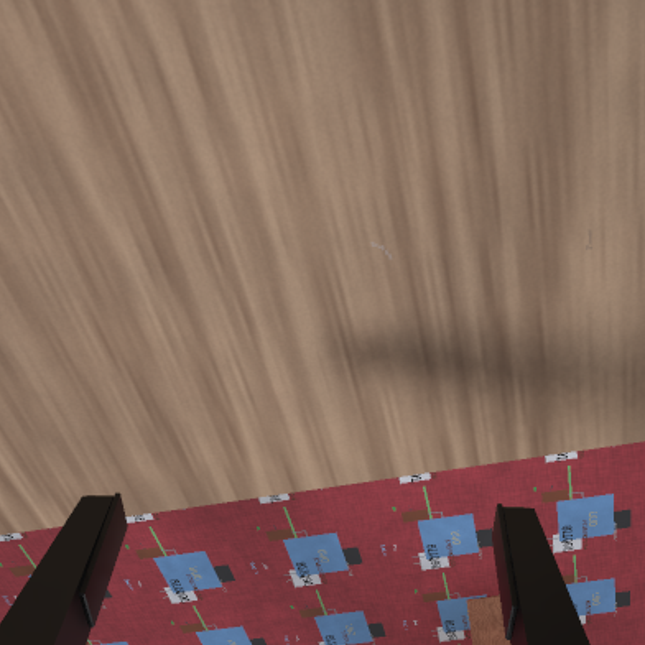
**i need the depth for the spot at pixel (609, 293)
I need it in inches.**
Relative to the camera, the spot at pixel (609, 293) sits at a depth of 7.1 in.

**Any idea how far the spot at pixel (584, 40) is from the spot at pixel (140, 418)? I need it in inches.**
Between the spot at pixel (584, 40) and the spot at pixel (140, 418), the distance is 5.4 in.

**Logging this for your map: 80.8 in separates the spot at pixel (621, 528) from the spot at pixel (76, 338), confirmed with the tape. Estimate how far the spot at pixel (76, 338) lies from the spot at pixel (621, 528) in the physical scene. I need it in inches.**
The straight-line distance between the spot at pixel (621, 528) and the spot at pixel (76, 338) is 80.8 in.

